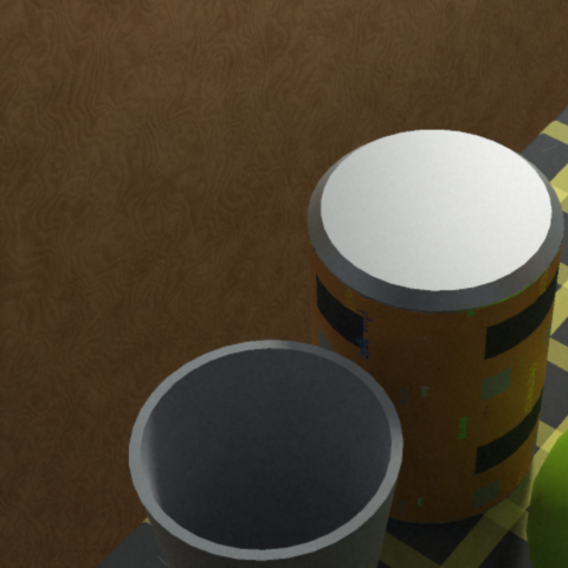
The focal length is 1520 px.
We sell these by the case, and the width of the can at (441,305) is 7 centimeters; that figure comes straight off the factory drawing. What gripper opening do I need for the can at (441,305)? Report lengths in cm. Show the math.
Actual span ≈ 7.0 cm, as given
There's nothing to calculate: the width is 7.0 cm.
